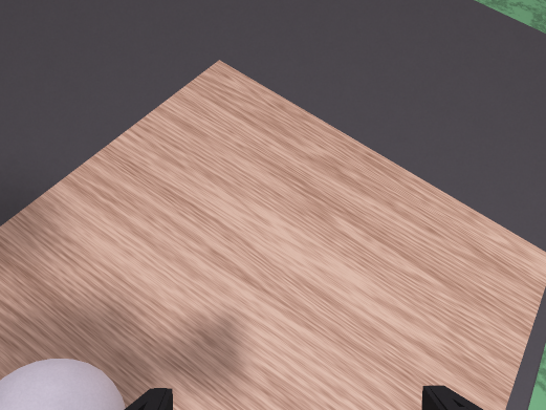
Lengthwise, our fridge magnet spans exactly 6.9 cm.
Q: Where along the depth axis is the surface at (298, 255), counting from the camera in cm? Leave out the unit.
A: 26
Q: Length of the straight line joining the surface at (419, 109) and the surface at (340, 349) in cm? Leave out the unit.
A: 20.6
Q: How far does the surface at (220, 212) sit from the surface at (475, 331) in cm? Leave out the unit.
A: 16.1
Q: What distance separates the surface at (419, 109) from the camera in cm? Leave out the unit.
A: 34.9
